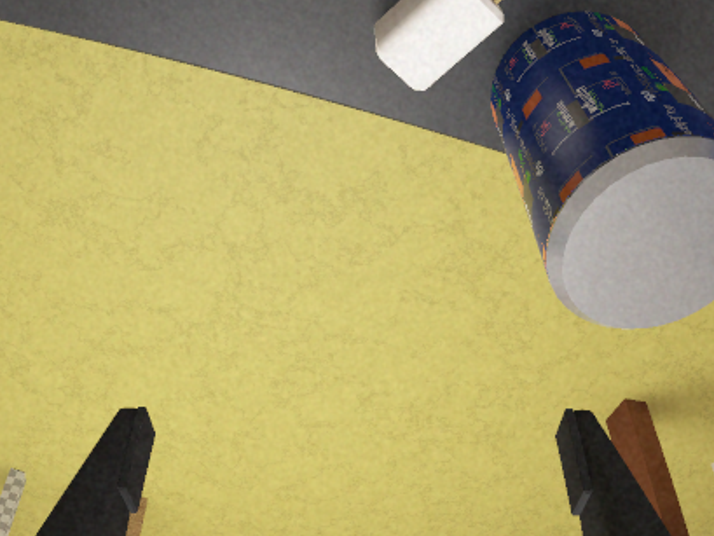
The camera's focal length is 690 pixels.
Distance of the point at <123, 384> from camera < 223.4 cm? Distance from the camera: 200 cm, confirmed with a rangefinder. yes
